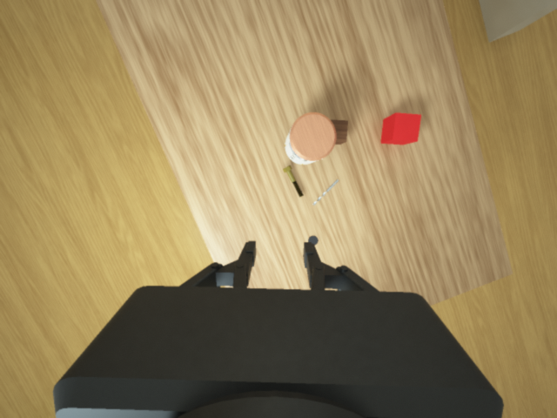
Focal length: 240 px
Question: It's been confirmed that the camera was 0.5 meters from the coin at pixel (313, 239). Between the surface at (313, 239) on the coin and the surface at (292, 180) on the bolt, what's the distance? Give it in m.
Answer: 0.134 meters.

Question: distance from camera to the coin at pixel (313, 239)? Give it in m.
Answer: 0.5 meters.

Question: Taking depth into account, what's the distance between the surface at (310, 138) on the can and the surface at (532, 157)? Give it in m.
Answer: 1.845 meters.

